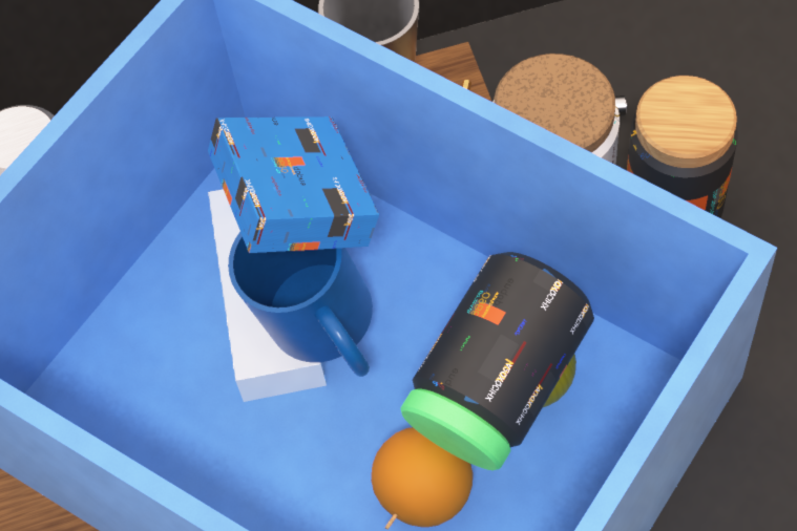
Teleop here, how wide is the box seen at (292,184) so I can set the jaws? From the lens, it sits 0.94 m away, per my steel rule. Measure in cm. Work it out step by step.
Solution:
Depth ≈ 94.0 cm (your figure)
Edges: (221, 186), (361, 178)
Span in the image = √((361 − 221)² + (186 − 178)²) = 140 px
Focal length ≈ 1610 px
Physical span = depth × span in the image / focal length = 94.0 × 140 / 1610 = 8.2 cm
